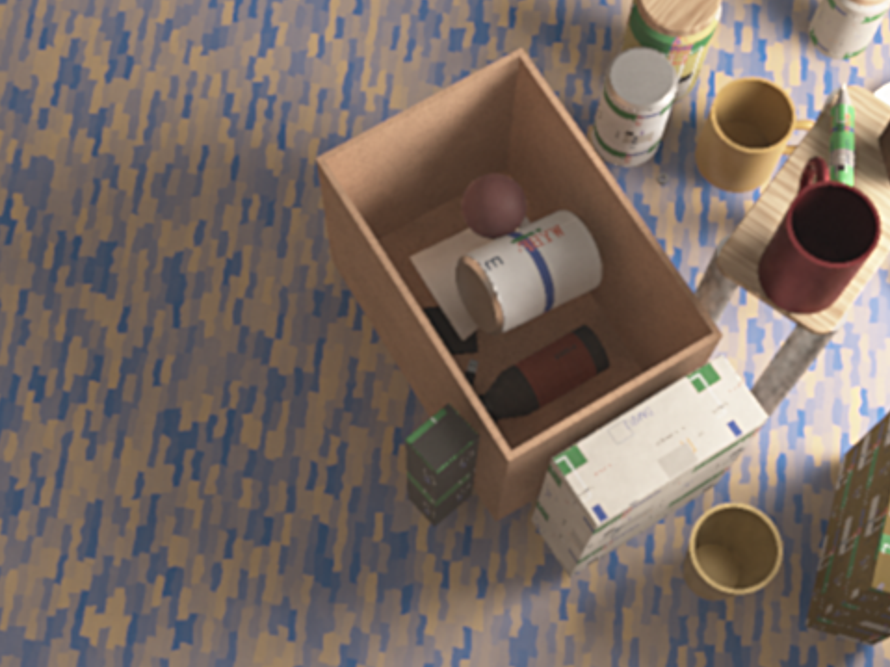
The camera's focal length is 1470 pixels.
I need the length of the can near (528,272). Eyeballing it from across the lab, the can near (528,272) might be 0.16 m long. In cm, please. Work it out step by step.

Depth ≈ 126.3 cm
Opposite edges: (463, 303), (595, 239)
Apparent size = √((595 − 463)² + (303 − 239)²) = 147 px
Actual size = depth × apparent size / focal length = 126.3 × 147 / 1470 = 12.6 cm
